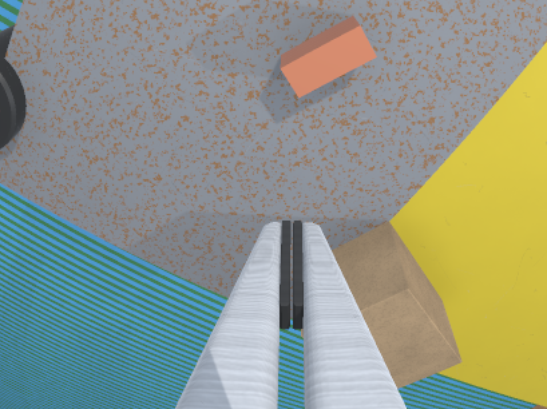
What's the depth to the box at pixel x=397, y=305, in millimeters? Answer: approx. 319 millimeters
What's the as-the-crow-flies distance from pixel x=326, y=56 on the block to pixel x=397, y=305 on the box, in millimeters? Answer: approx. 189 millimeters
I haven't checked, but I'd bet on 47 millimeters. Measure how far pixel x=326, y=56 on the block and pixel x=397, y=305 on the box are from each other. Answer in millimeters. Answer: approx. 189 millimeters
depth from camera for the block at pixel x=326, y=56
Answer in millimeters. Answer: approx. 262 millimeters
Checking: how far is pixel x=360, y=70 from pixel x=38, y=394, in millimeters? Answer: approx. 2803 millimeters
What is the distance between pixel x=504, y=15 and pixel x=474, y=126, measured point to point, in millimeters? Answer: approx. 92 millimeters
